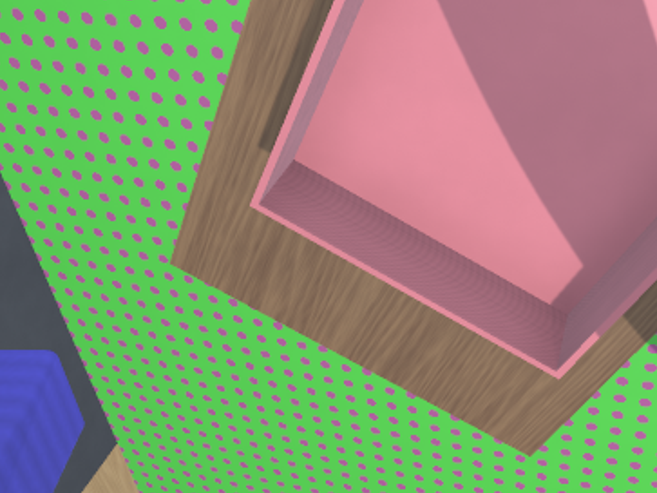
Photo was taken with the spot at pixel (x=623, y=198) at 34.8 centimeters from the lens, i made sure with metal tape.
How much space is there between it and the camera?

34.8 centimeters.

